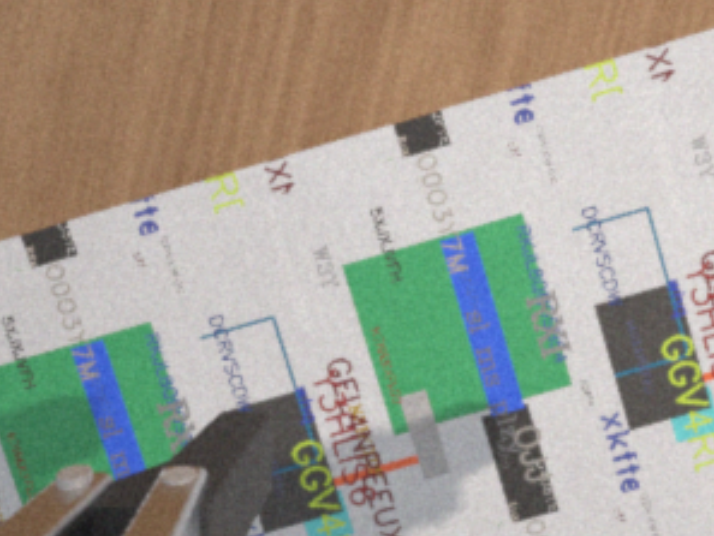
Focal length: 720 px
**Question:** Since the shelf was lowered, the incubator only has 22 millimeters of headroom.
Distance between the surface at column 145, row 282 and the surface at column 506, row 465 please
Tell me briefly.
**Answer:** Around 110 millimeters.

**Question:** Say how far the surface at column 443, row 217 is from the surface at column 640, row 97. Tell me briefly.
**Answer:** It comes to 61 millimeters.

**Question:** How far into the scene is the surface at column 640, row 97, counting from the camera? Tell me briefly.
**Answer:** Roughly 177 millimeters from the viewpoint.

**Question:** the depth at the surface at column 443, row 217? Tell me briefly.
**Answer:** Its depth is about 190 millimeters.

